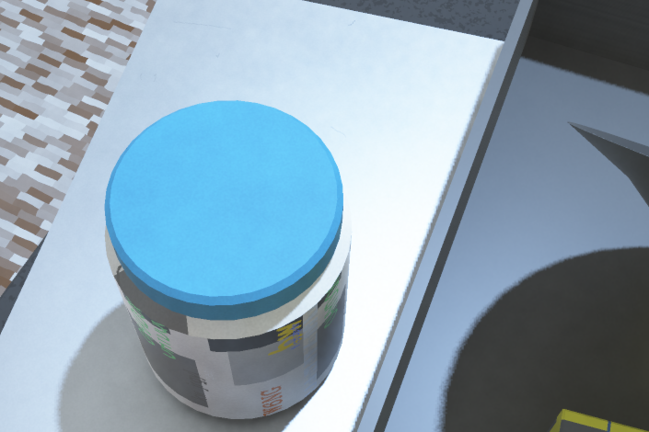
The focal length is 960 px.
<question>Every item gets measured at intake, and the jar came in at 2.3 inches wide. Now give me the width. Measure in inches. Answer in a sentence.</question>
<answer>Edge to edge, the jar spans 2.3 inches.</answer>
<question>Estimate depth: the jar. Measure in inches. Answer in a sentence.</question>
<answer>The jar has a depth from the camera of 8.6 inches.</answer>
